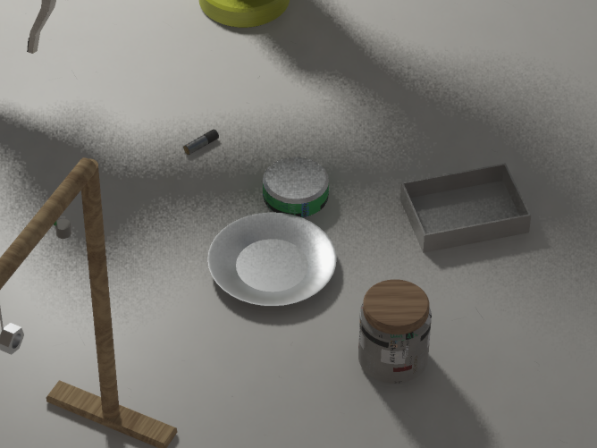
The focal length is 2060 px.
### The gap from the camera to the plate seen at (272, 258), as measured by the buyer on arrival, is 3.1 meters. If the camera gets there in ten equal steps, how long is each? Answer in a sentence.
Going by the figure you gave, it's 0.31 meters.

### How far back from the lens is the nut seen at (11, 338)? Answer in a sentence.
Measured from the camera, the nut seen at (11, 338) is 2.46 meters away.

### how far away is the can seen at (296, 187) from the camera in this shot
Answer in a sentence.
The can seen at (296, 187) is at a depth of 3.15 meters.

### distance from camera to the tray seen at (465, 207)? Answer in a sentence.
The z-distance from the camera to the tray seen at (465, 207) is 3.18 meters.

